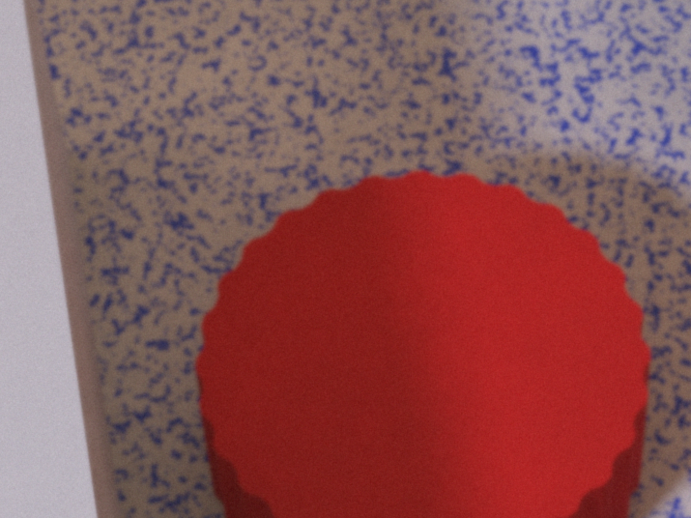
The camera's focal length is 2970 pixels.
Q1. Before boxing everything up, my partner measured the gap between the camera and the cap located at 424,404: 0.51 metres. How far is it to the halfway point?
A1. 0.255 metres.

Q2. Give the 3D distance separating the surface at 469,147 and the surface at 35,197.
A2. Around 0.141 metres.

